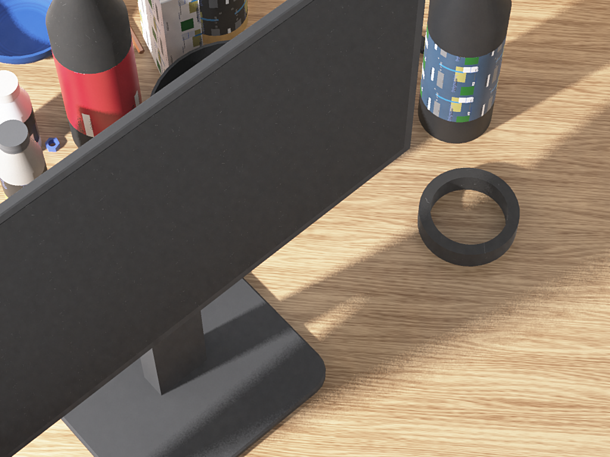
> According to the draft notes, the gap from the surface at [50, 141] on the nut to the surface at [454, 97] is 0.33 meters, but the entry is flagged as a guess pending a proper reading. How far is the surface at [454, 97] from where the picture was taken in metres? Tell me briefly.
It's 1.57 m away.
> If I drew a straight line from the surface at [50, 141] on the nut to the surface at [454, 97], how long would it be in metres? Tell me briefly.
0.41 m
